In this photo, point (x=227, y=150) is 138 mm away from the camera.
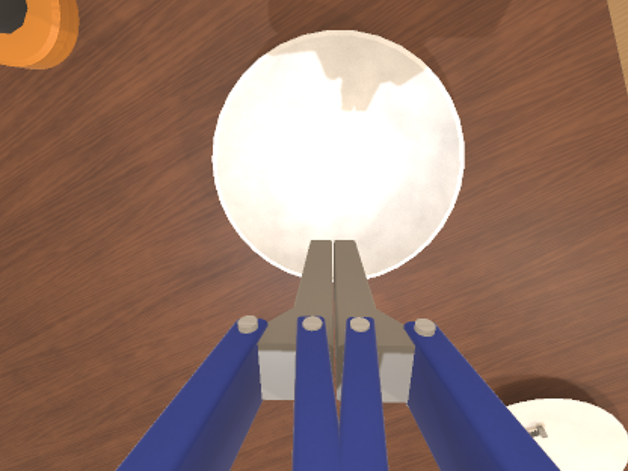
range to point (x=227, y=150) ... 138 mm
